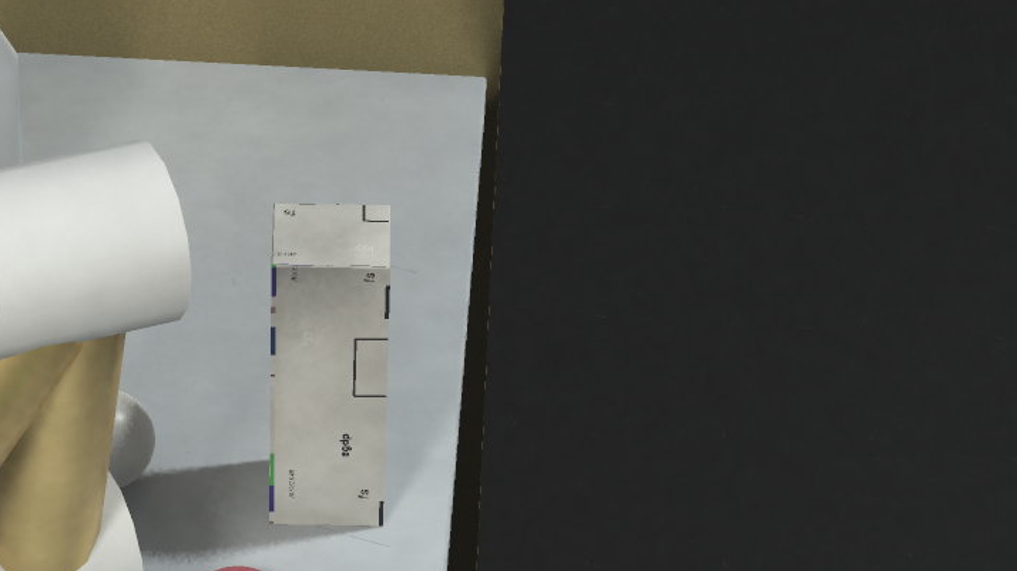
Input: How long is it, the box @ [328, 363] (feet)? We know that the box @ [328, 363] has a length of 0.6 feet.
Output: 0.6 feet
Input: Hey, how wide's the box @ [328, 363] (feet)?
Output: 0.2 feet
